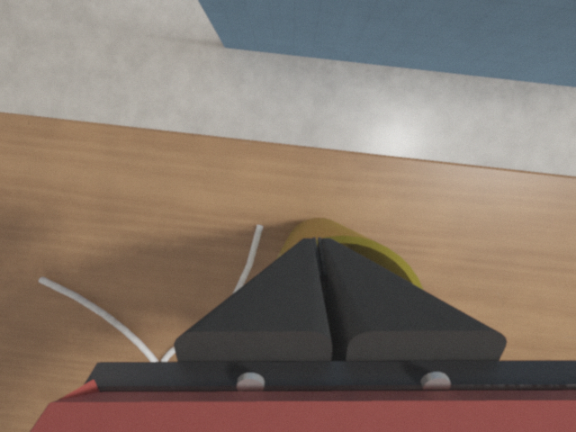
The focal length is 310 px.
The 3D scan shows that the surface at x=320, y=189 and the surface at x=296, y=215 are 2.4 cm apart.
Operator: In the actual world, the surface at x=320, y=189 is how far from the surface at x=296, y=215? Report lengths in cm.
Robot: It's 2.4 cm.
